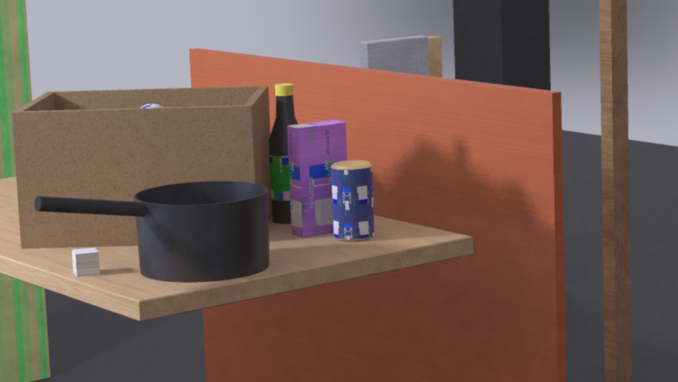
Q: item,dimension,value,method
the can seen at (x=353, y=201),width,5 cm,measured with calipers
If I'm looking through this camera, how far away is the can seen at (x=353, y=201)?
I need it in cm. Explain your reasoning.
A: True size ≈ 5.0 cm (your figure)
Edge pixels: (332, 201), (373, 200)
Size in pixels = √((373 − 332)² + (201 − 200)²) = 41 px
Focal length ≈ 1910 px
Distance from the camera = focal length × true size / size in pixels = 1910 × 5.0 / 41 = 232.9 cm
